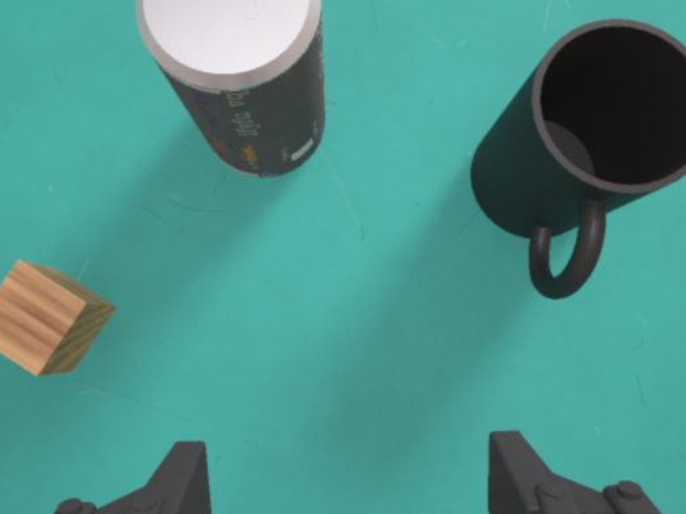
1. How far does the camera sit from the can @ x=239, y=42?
201 mm
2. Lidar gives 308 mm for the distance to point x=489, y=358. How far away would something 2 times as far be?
616 mm
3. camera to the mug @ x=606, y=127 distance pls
293 mm
